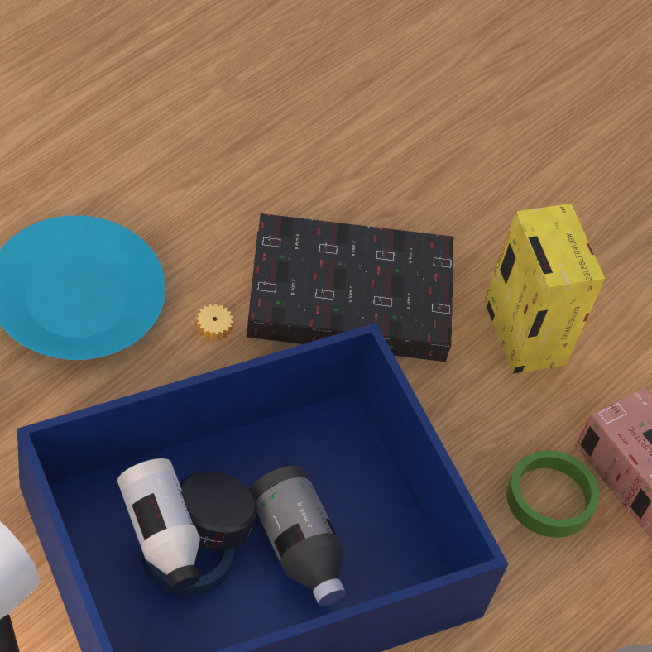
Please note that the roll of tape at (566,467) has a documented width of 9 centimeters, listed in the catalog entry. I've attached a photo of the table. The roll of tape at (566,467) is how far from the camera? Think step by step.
Actual size ≈ 9.0 cm (your figure)
Opposite edges: (512, 473), (592, 514)
Apparent size = √((592 - 512)² + (514 - 473)²) = 90 px
Focal length ≈ 1660 px
Depth = focal length × actual size / apparent size = 1660 × 9.0 / 90 = 166.0 cm
